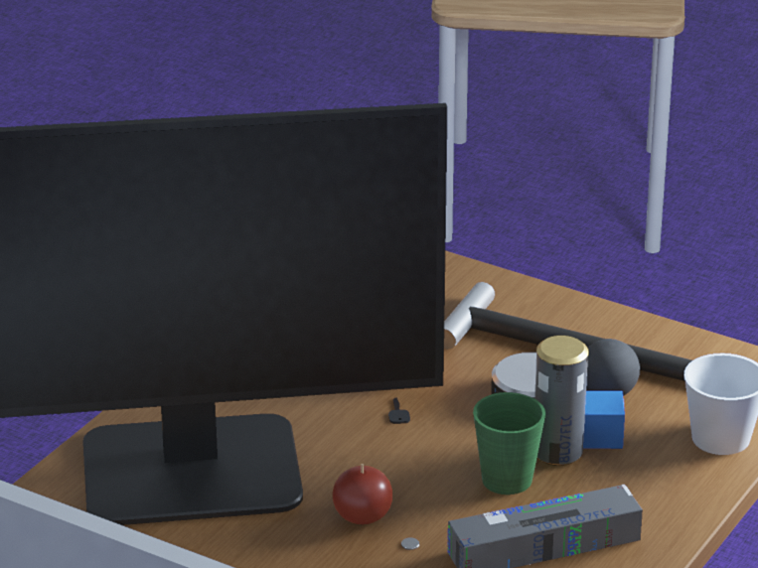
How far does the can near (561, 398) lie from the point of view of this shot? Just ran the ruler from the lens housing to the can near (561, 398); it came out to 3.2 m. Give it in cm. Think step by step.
Depth ≈ 320.0 cm (your figure)
Answer: 320.0 cm
